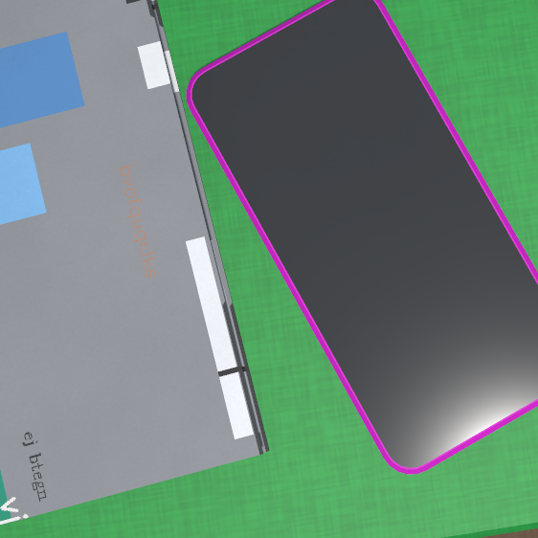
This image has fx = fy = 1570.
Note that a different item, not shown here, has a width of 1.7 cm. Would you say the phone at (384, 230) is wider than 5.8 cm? yes
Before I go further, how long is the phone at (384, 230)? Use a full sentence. The longest visible dimension of the phone at (384, 230) is 14.2 cm.
